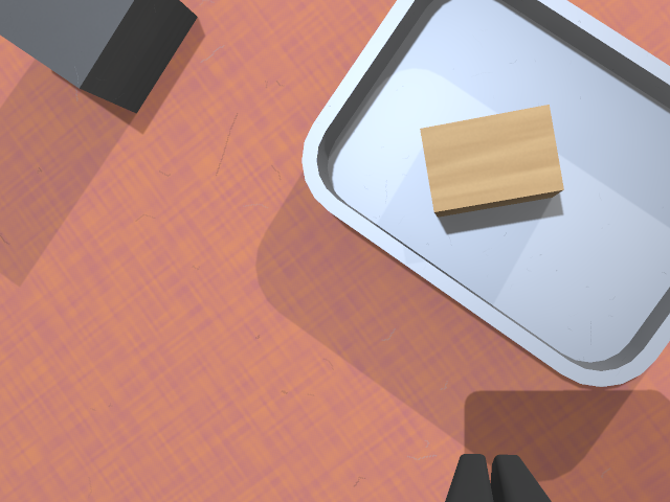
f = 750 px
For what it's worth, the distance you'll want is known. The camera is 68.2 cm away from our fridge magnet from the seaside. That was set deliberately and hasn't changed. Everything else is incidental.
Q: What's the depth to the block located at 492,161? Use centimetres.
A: approximately 21.8 cm
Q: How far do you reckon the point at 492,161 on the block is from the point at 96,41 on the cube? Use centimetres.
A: approximately 12.3 cm
